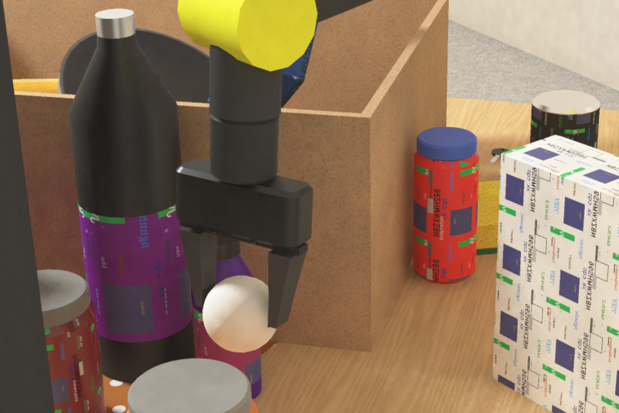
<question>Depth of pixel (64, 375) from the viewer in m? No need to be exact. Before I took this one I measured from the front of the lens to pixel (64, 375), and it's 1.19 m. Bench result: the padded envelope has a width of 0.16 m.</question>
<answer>It's 1.19 m away.</answer>
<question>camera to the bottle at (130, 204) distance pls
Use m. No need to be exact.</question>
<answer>It's 1.25 m away.</answer>
